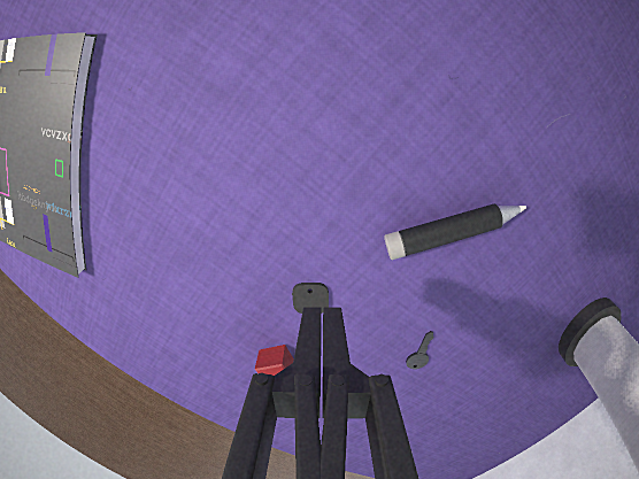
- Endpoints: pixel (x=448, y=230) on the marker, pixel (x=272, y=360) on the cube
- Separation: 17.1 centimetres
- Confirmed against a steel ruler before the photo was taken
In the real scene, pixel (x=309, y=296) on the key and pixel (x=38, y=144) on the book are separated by 25.5 centimetres, point to point.
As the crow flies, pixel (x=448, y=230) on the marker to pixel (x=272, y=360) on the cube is 17.1 centimetres.
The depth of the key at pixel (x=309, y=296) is 23 centimetres.
